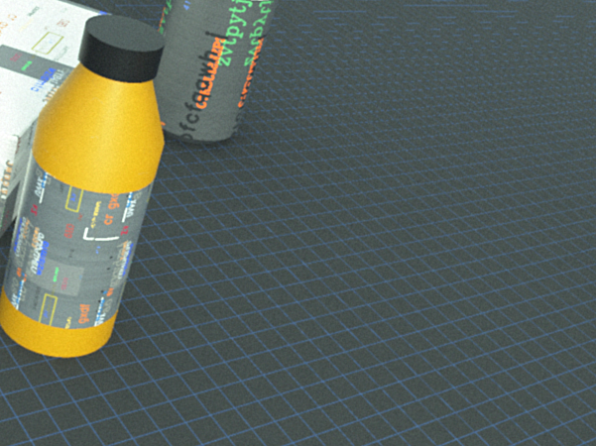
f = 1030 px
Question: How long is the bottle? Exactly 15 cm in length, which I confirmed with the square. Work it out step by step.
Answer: True size = 15.0 cm, as given
No estimate is needed, so the answer is 15.0 cm.
